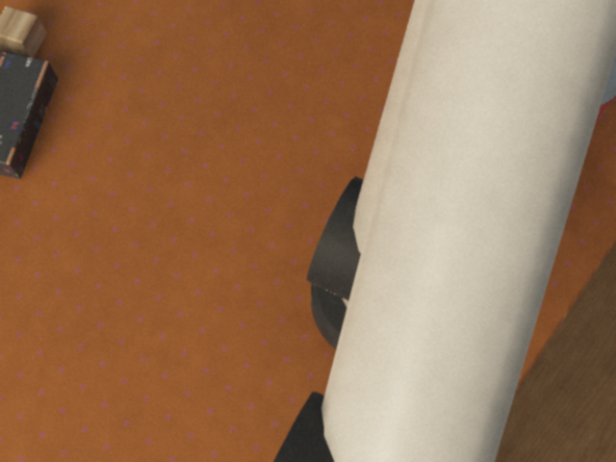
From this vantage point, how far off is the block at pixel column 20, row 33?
24.4 inches.
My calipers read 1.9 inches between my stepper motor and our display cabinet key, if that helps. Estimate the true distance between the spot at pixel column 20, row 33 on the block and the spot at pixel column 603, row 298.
36.2 inches.
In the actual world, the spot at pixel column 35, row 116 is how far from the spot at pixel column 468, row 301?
18.6 inches.
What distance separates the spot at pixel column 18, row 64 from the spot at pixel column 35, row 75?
0.6 inches.
